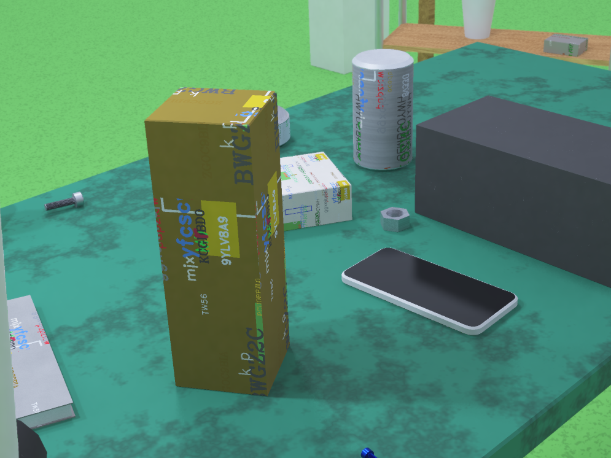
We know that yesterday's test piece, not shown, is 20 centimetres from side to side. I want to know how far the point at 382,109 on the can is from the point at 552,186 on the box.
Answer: Approximately 25.1 centimetres.
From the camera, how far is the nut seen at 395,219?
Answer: Approximately 91.1 centimetres.
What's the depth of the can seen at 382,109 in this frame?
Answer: Approximately 101.1 centimetres.
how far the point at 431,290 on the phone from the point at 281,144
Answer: Approximately 37.5 centimetres.
